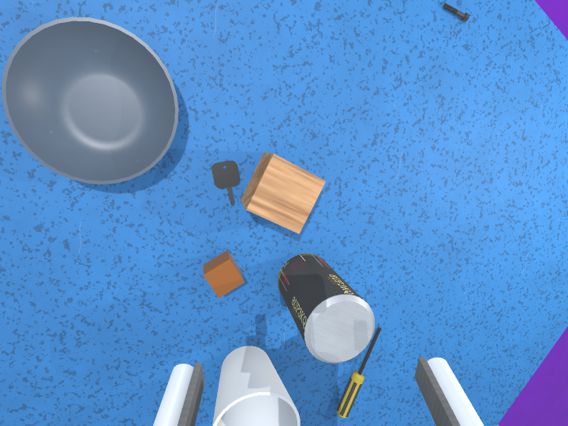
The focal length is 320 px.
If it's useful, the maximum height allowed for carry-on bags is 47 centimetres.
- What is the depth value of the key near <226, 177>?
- 35.1 centimetres
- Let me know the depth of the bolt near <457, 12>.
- 36.9 centimetres
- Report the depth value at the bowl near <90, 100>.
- 30.8 centimetres
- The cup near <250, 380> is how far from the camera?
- 32.6 centimetres
